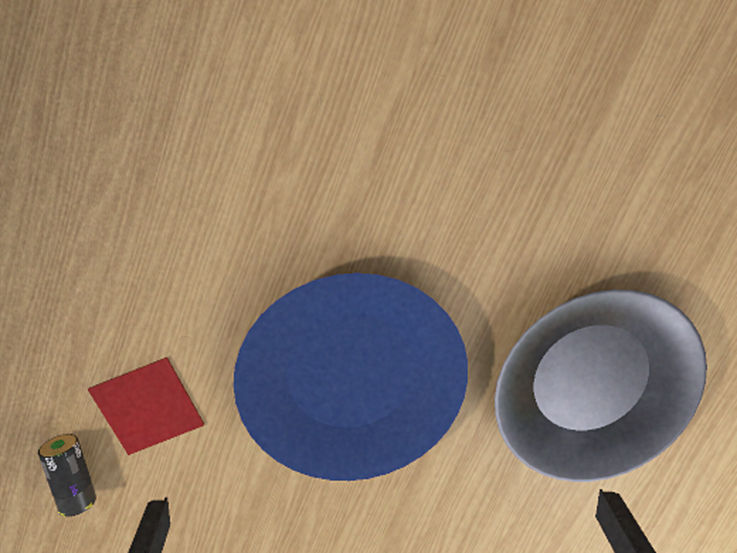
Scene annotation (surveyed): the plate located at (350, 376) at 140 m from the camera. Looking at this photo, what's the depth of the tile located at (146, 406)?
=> 0.454 m
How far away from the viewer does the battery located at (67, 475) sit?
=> 0.441 m
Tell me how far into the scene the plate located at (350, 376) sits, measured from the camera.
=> I think there's been a mix-up: it looks like 0.463 m, not 140 m.
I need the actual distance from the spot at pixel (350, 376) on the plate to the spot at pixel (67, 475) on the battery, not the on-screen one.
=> 0.203 m
